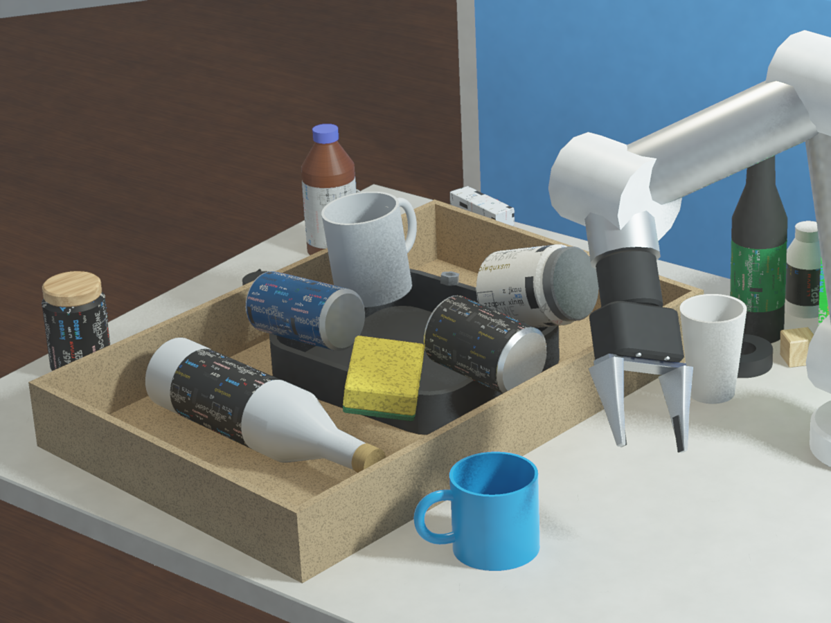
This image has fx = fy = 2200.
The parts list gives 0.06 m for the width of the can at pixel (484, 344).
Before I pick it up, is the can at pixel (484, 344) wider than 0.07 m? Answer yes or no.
no
